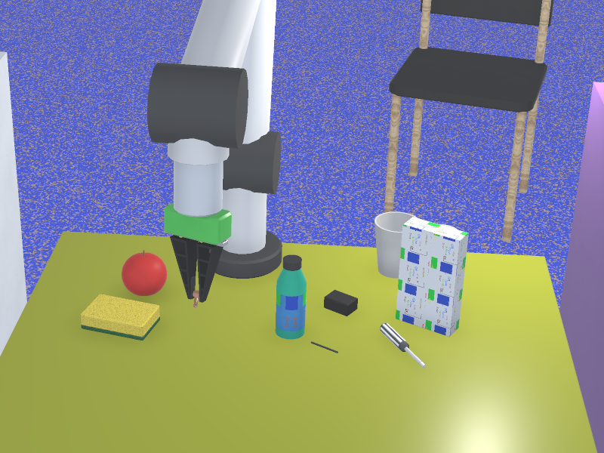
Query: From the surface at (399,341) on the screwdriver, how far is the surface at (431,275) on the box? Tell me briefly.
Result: Close to 0.12 meters.
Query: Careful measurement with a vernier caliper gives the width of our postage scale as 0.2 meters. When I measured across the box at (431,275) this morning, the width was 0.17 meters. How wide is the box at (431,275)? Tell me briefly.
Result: 0.17 meters wide.
